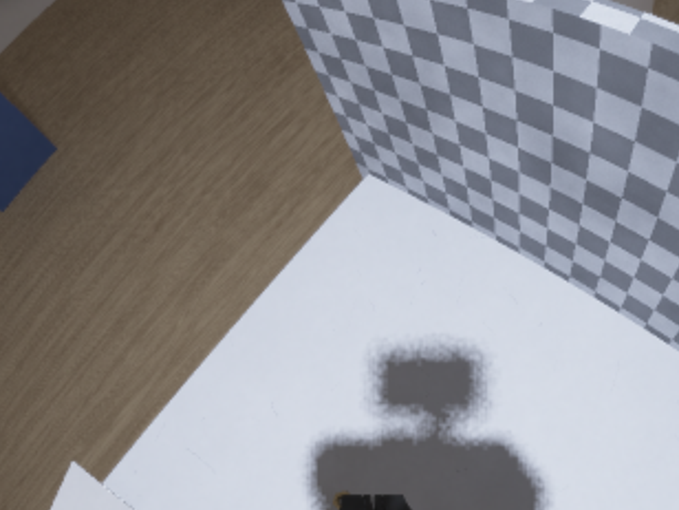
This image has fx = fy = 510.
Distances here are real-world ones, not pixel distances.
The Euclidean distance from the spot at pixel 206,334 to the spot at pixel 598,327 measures 107.6 centimeters.
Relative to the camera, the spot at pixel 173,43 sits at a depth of 215.1 centimeters.
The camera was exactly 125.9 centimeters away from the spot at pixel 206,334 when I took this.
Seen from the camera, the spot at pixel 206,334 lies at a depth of 125.9 centimeters.
